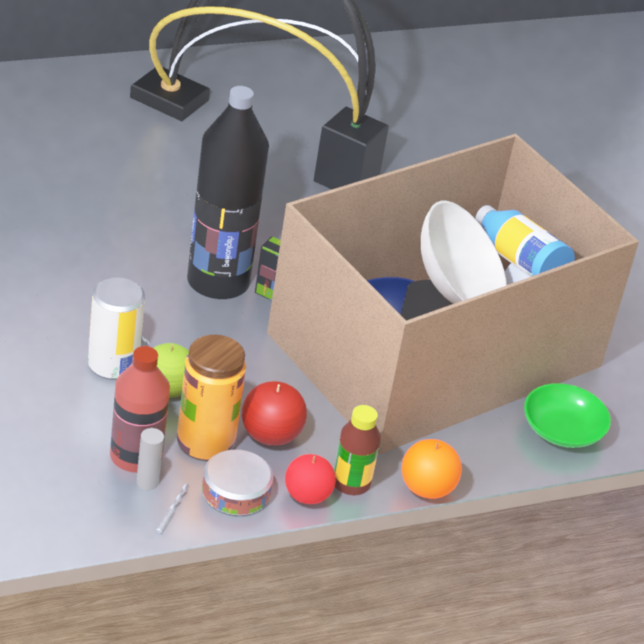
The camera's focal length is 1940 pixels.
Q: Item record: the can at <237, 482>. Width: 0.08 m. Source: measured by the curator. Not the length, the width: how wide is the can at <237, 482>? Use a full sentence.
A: Width-wise, the can at <237, 482> comes in at 0.08 m.
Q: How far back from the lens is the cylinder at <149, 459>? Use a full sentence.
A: The cylinder at <149, 459> is at a depth of 2.24 m.
